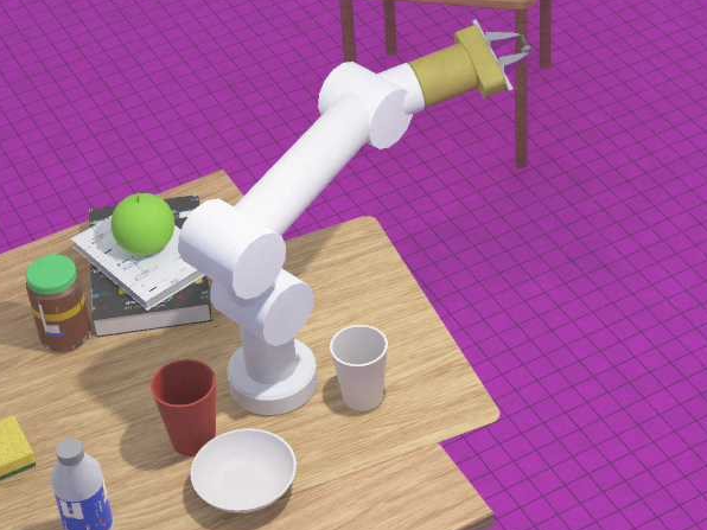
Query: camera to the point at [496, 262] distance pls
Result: 3.65 meters
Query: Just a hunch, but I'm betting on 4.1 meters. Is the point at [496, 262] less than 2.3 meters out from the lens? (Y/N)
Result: N
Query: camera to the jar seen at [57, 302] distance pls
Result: 2.21 meters
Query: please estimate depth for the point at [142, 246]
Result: 2.29 meters
